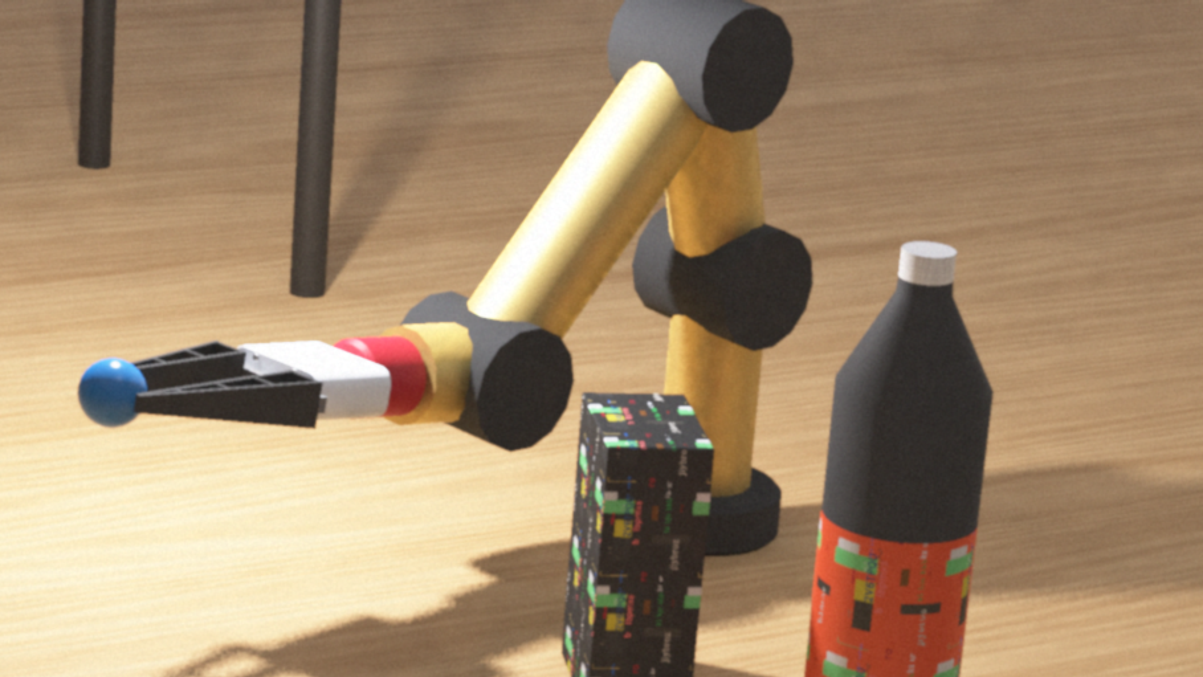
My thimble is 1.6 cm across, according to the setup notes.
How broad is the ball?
4 cm
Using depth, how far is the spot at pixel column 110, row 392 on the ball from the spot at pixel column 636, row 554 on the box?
32 cm
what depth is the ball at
224 cm
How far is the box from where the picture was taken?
229 cm
